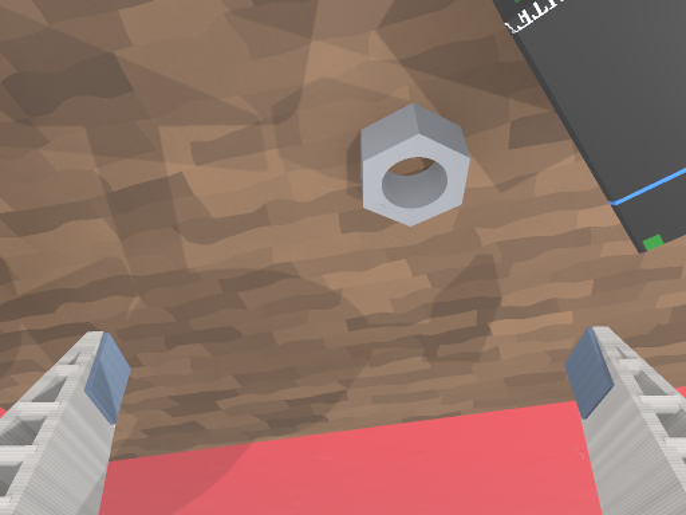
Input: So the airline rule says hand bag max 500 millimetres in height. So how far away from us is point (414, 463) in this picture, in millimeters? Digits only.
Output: 301
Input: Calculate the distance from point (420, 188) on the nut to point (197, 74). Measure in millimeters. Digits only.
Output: 63
